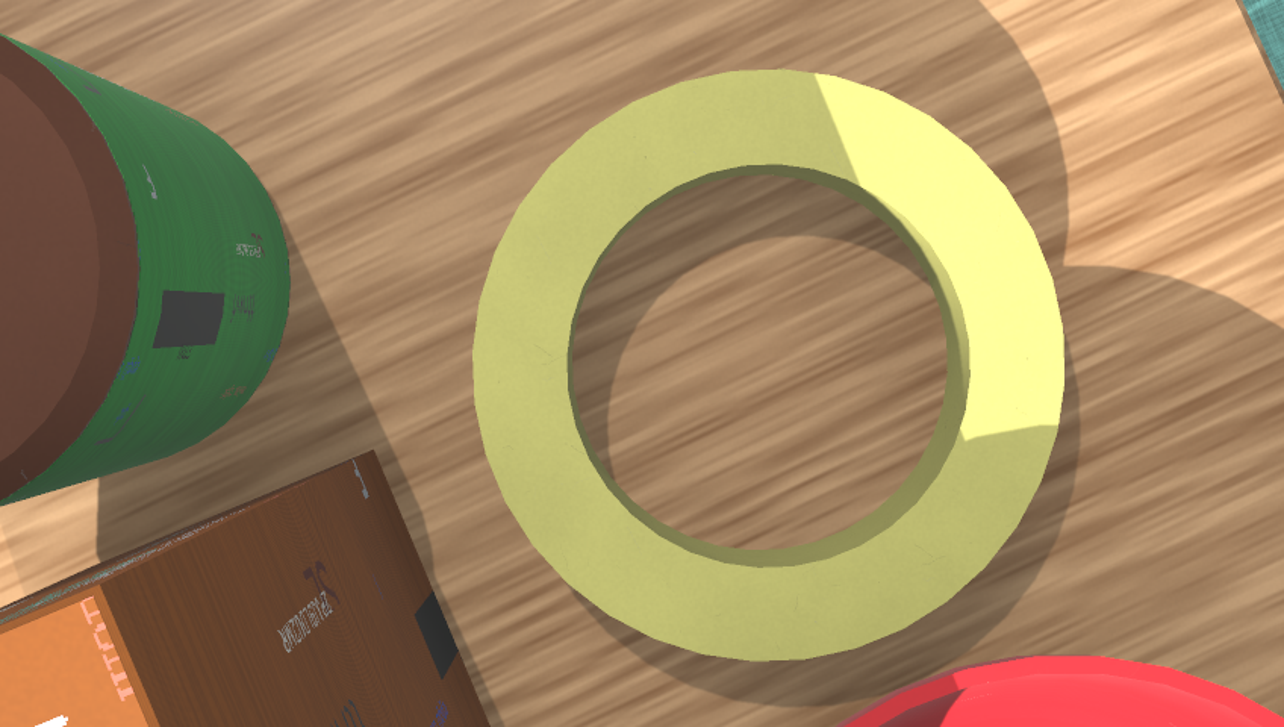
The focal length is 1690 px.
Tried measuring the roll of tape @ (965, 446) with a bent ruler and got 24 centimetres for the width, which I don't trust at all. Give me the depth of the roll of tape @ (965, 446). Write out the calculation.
True size ≈ 11.1 cm
Edges: (473, 365), (1063, 365)
Apparent size = 1063 − 473 = 590 px
Distance from the camera = focal length × true size / apparent size = 1690 × 11.1 / 590 = 31.8 cm
